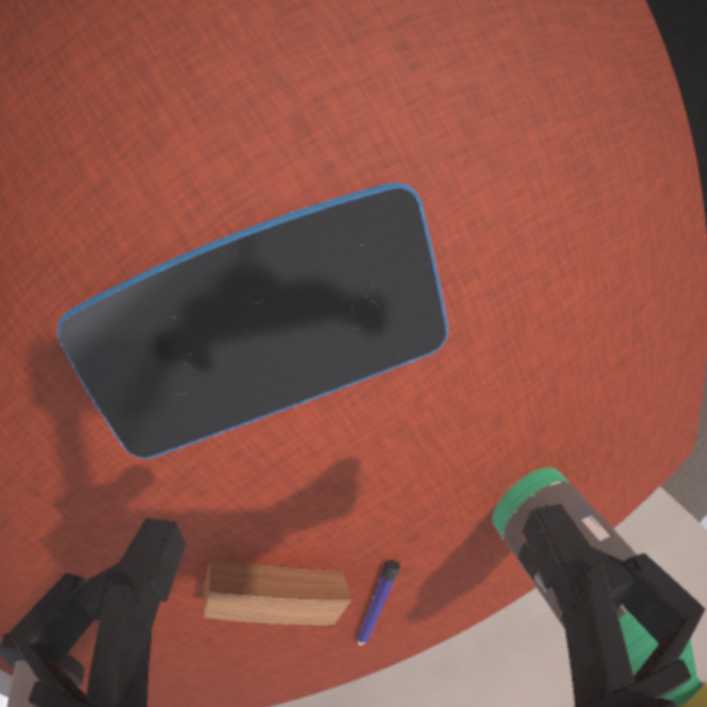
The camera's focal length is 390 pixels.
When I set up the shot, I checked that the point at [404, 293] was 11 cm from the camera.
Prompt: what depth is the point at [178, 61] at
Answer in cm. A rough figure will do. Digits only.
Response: 7

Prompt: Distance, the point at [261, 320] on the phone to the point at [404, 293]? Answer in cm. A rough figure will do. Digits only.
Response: 4

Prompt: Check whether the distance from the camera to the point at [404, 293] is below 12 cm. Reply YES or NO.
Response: YES

